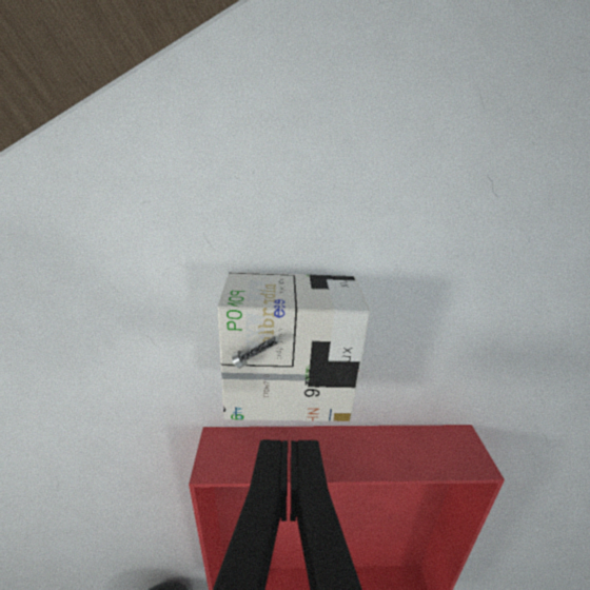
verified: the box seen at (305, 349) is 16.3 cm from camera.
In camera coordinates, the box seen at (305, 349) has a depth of 16.3 cm.
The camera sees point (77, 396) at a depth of 22.2 cm.
